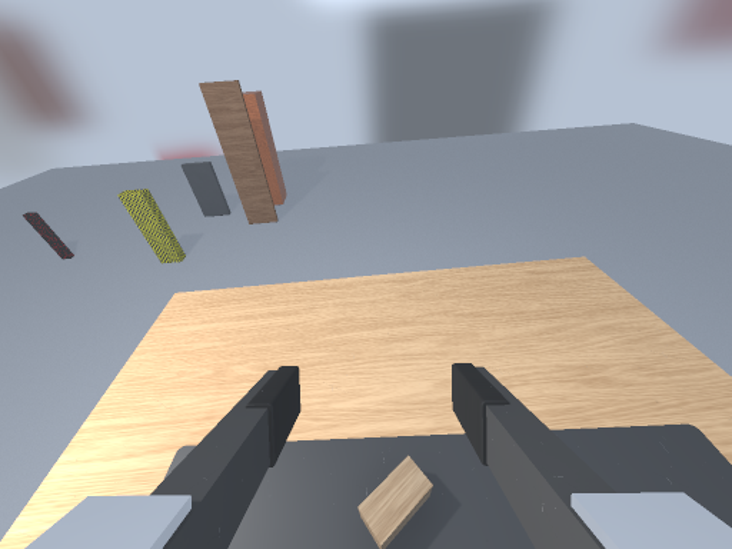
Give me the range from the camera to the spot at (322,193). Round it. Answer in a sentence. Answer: It's 2.78 metres away.
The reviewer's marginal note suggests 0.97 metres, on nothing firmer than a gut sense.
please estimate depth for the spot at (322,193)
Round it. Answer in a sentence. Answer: The camera is 2.78 metres from the spot at (322,193).
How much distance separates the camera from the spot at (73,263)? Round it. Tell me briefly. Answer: About 2.01 metres.
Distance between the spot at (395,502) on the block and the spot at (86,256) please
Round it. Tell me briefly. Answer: Around 2.84 metres.
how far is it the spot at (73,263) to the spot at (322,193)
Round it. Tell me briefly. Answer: Around 2.01 metres.
